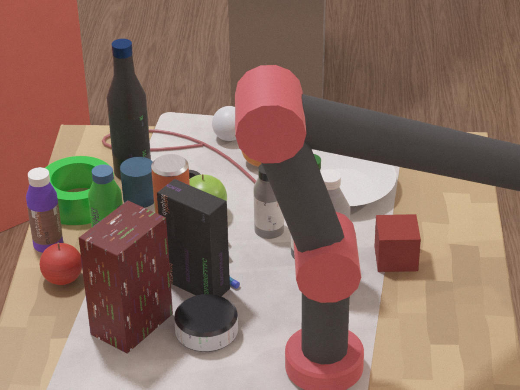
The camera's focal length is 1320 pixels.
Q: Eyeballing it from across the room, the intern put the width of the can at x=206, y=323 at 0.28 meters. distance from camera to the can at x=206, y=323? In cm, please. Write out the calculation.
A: Real size ≈ 8.4 cm
Edges: (174, 325), (237, 320)
Apparent size = √((237 − 174)² + (325 − 320)²) = 63 px
Distance = focal length × real size / apparent size = 1320 × 8.4 / 63 = 176.0 cm
